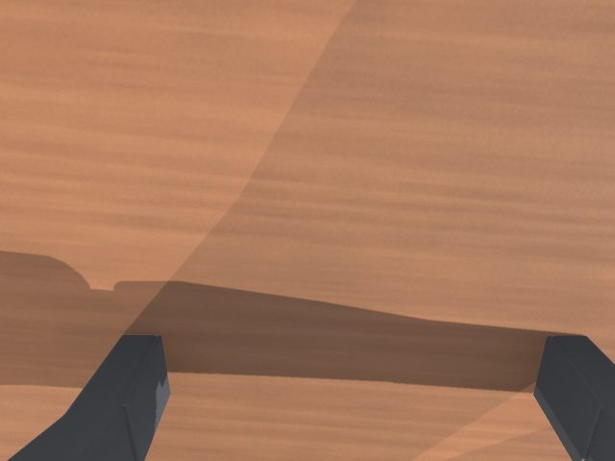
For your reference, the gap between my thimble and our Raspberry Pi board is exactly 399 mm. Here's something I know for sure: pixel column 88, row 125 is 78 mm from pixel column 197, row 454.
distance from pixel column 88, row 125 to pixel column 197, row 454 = 78 mm.
